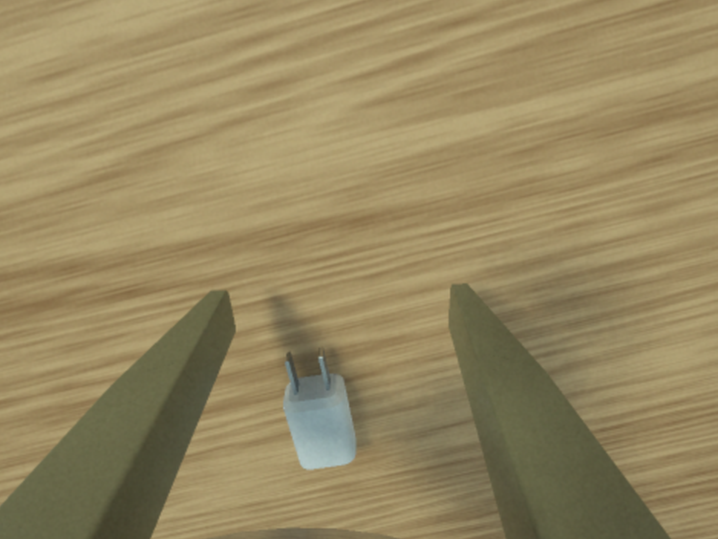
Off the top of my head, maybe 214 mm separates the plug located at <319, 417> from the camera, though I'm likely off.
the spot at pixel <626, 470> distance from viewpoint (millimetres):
225
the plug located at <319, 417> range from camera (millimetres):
174
